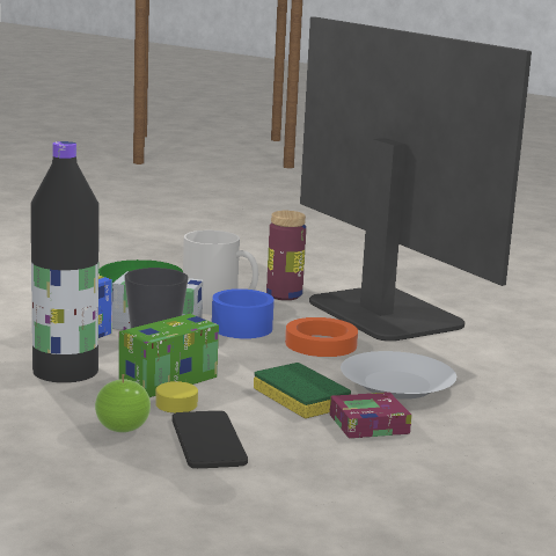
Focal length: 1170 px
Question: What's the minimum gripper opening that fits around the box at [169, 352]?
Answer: roughly 0.08 m

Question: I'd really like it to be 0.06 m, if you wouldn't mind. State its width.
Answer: About 0.08 m across.

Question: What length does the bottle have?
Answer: It comes to about 0.32 m.

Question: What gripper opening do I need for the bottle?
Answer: Approximately 0.08 m.

